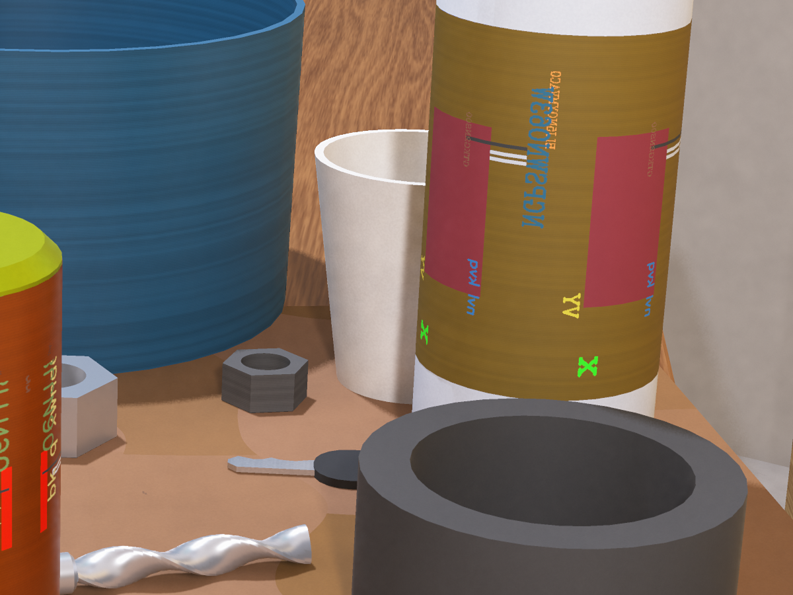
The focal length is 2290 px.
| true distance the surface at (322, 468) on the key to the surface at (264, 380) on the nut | 6 cm. |
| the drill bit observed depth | 64 cm. |
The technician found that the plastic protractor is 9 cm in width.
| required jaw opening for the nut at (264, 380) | 3 cm. |
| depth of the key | 72 cm. |
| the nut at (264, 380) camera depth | 76 cm. |
